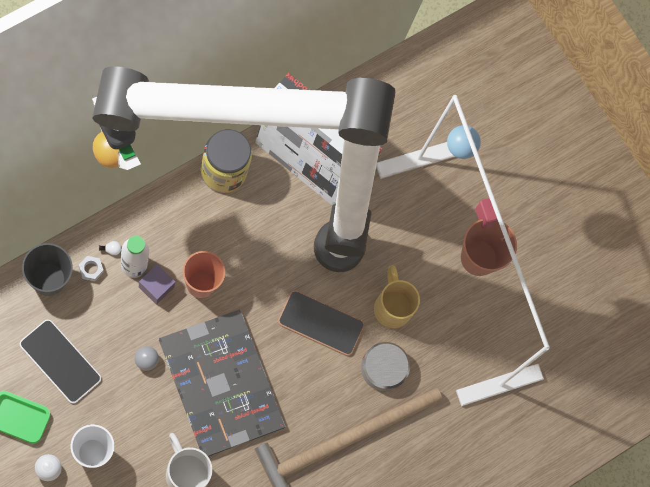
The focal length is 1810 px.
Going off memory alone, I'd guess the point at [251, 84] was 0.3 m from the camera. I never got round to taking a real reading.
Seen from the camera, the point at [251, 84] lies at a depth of 3.84 m.
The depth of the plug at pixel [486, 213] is 2.99 m.
